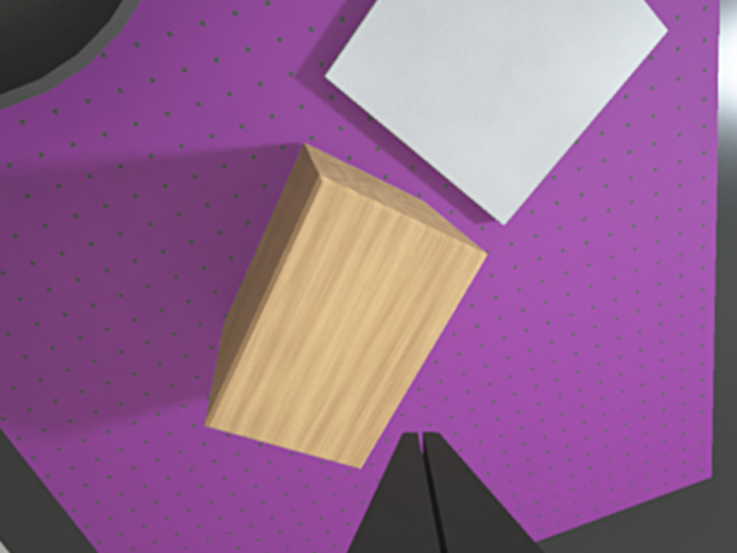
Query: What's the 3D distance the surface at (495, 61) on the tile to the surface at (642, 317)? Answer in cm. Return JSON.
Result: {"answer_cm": 13.8}
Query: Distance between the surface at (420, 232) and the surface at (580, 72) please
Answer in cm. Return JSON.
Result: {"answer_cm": 10}
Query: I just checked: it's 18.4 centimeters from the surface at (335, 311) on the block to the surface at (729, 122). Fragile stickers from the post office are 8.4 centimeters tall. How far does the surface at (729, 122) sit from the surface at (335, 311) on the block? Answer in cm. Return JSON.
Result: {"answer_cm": 18.4}
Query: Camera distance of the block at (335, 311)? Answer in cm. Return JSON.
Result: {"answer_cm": 13.1}
